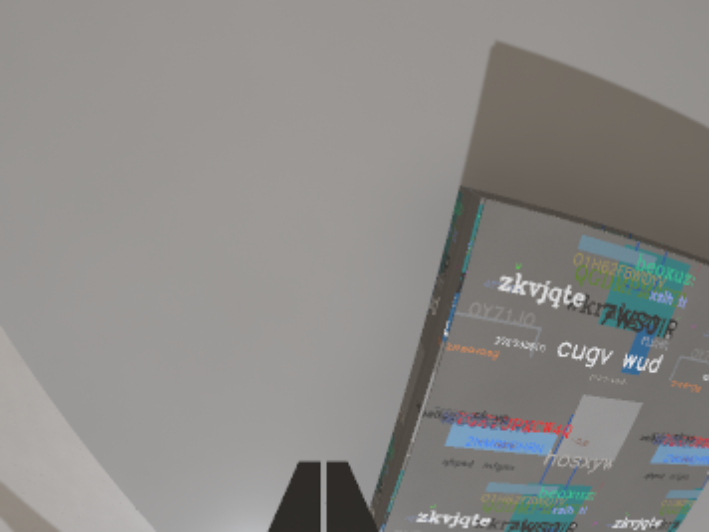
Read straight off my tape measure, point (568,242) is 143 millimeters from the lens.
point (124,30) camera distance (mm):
137
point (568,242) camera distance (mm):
143
